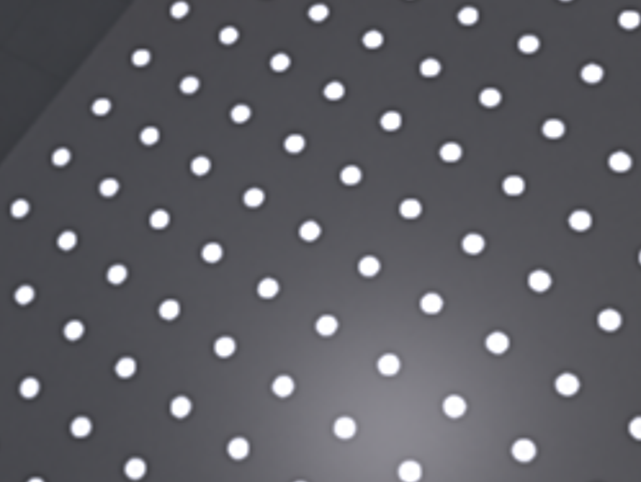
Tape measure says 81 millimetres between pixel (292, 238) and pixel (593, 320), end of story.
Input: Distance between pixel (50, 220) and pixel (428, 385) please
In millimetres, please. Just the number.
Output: 119
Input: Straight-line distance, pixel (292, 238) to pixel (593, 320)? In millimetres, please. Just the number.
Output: 81
